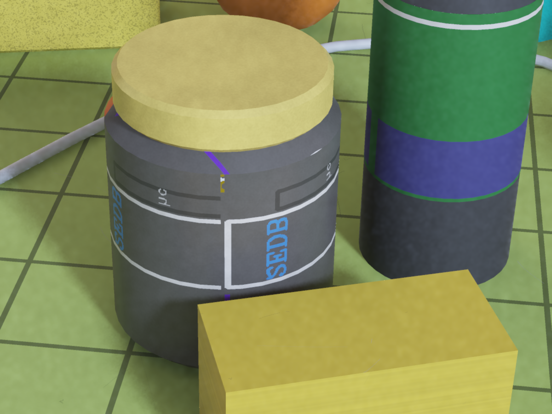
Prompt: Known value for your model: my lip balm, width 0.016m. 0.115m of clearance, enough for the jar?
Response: yes

